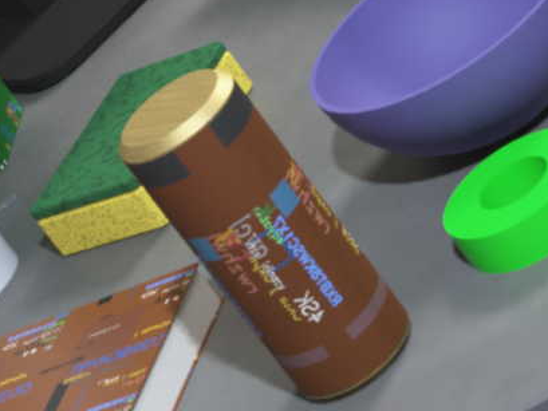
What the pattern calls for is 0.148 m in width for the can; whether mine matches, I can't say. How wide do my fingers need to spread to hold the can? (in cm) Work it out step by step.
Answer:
Distance ~ 110.7 cm
Edges: (212, 275), (319, 195)
Size in pixels = sqrt((319 - 212)**2 + (275 - 195)**2) = 134 px
Focal length ~ 2870 px
Real size = distance * size in pixels / focal length = 110.7 * 134 / 2870 = 5.2 cm
